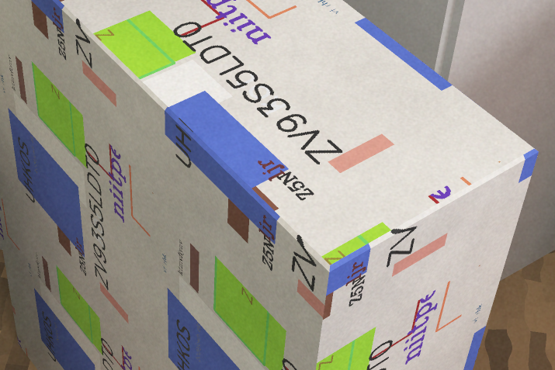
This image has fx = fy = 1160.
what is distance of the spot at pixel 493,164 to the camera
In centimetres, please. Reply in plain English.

In camera coordinates, the spot at pixel 493,164 has a depth of 24.6 centimetres.

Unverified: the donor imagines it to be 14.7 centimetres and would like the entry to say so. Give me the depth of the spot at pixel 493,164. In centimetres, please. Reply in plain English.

The spot at pixel 493,164 is at a depth of 24.6 centimetres.

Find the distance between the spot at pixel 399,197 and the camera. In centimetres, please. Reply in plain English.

Relative to the camera, the spot at pixel 399,197 sits at a depth of 23.8 centimetres.

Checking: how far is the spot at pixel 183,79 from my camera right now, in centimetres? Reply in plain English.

Relative to the camera, the spot at pixel 183,79 sits at a depth of 26 centimetres.

